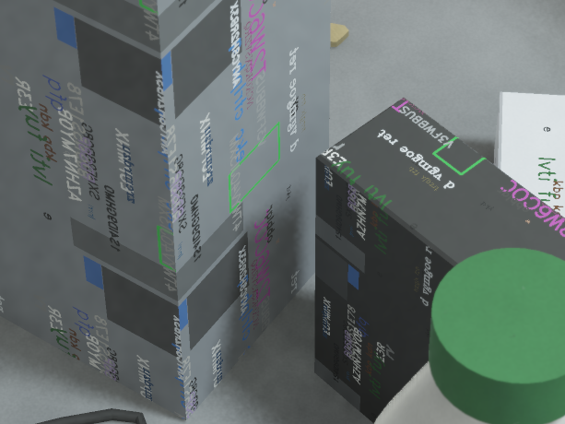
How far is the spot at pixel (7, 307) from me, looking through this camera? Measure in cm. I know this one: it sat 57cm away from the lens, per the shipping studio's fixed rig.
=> 57cm
